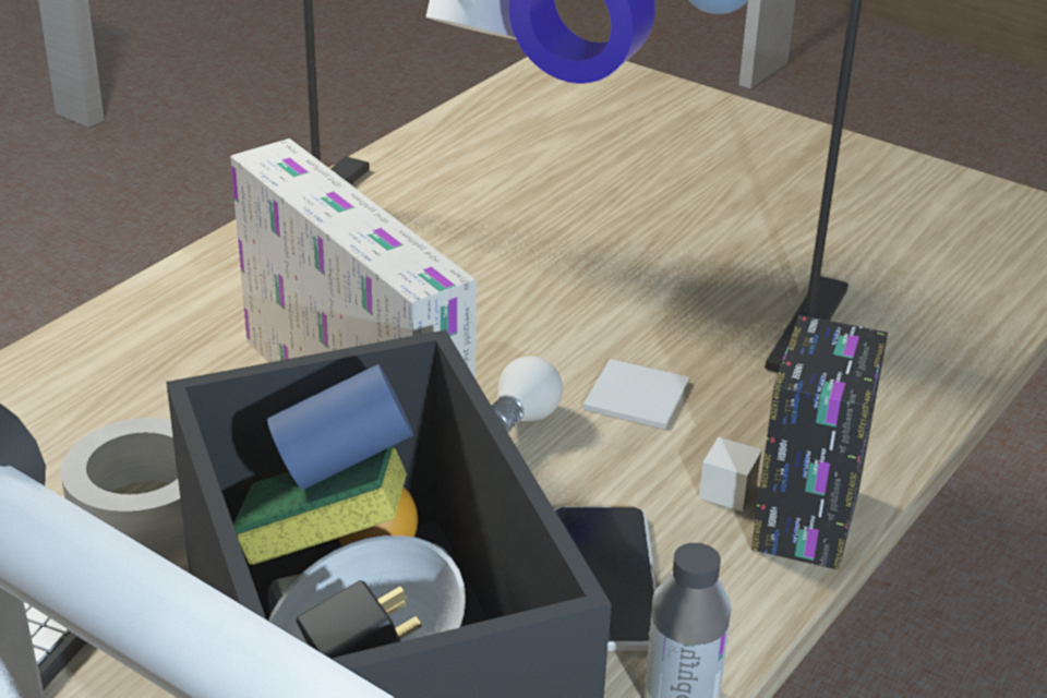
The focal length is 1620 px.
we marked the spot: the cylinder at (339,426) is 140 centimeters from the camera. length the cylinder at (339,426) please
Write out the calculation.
Depth ≈ 140.0 cm (your figure)
Endpoints: (281, 456), (397, 399)
Apparent span = √((397 − 281)² + (456 − 399)²) = 129 px
True span = depth × apparent span / focal length = 140.0 × 129 / 1620 = 11.1 cm
